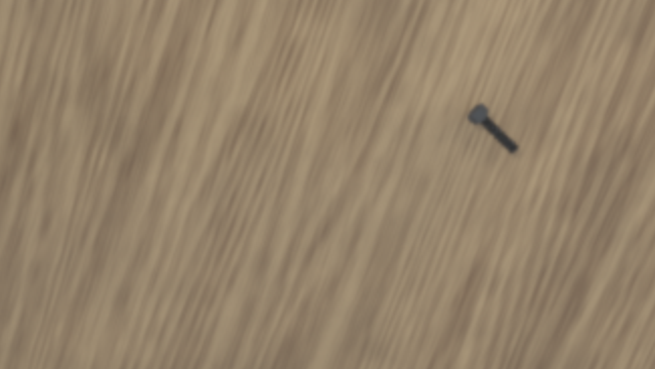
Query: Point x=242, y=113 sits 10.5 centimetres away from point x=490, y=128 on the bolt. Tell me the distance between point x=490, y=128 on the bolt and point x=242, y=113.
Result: 10.5 centimetres
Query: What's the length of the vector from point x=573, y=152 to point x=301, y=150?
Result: 11.9 centimetres
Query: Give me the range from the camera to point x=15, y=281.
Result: 36.5 centimetres
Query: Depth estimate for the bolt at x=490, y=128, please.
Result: 33.7 centimetres
